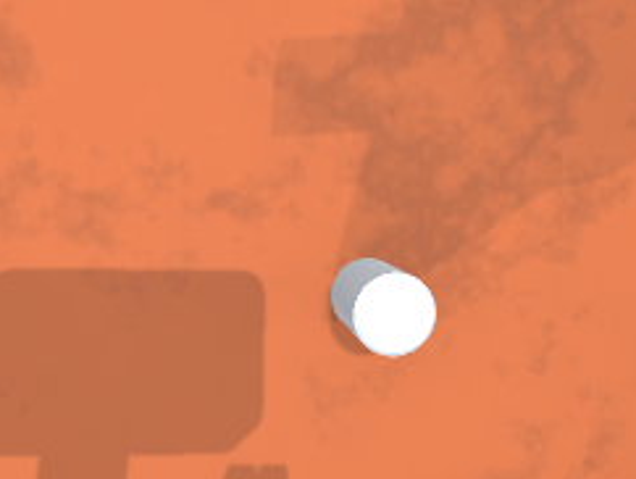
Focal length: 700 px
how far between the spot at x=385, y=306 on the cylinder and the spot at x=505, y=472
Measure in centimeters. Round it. 8 centimeters
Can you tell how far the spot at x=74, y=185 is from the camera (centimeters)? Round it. 17 centimeters
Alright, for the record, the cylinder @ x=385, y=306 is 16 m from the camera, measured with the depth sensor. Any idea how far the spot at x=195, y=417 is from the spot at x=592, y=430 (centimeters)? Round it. 11 centimeters
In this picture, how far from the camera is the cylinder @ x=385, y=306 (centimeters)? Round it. That 16 m doesn't fit this picture. I'd estimate 16 centimeters.
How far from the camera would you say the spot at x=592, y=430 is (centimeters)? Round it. 20 centimeters
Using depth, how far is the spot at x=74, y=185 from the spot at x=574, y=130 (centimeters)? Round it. 13 centimeters
